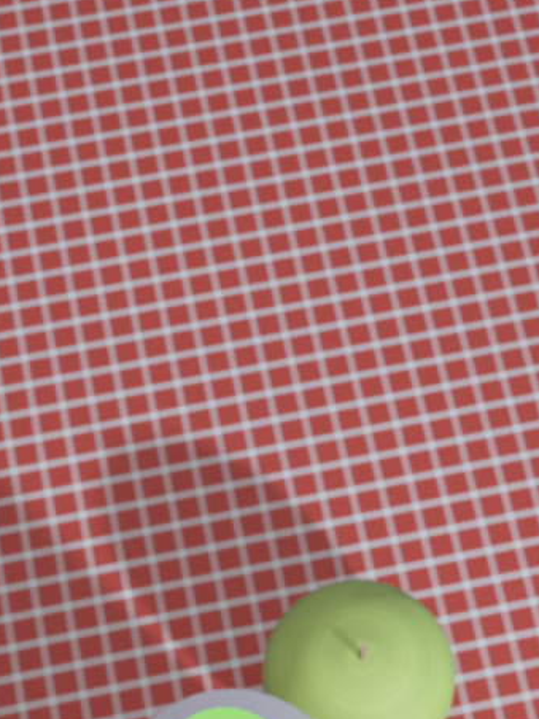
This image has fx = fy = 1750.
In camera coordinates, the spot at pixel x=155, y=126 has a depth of 64.3 centimeters.
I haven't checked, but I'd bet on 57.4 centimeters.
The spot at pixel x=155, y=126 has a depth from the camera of 64.3 centimeters.
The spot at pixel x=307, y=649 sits 51.6 centimeters from the camera.
